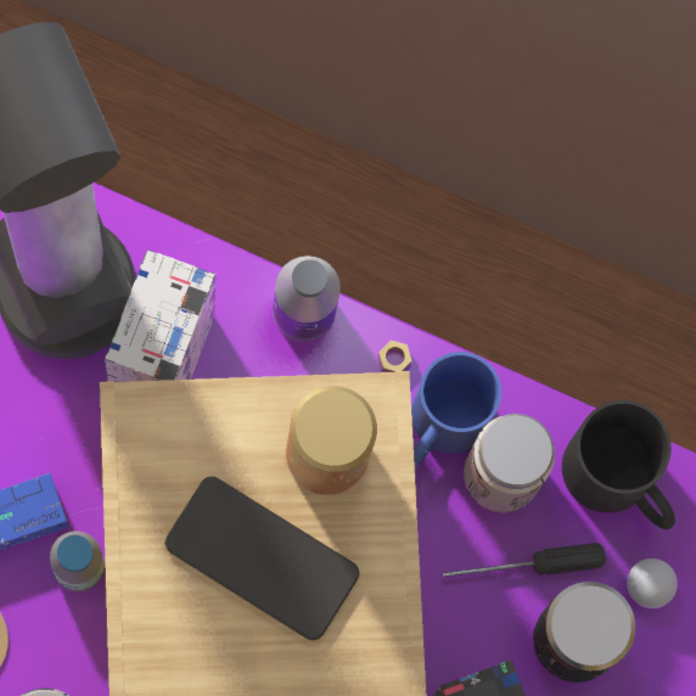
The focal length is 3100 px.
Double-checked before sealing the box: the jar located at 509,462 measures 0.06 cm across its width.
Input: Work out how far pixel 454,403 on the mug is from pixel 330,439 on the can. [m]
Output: 0.39 m
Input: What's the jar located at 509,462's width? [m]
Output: About 0.06 m, going by the photo. Is 0.06 cm a typo?
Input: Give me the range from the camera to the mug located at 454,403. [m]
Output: 2.71 m
